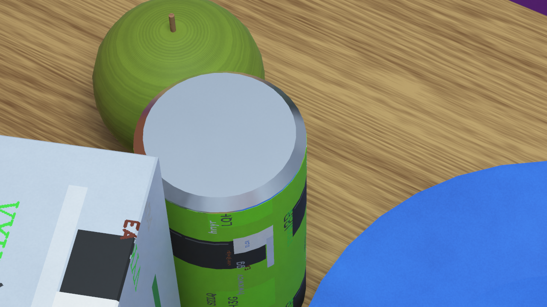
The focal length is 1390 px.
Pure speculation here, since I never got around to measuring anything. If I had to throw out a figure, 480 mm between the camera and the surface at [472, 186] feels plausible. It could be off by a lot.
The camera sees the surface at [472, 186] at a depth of 634 mm.
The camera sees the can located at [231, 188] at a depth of 510 mm.
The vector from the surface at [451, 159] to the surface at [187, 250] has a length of 177 mm.
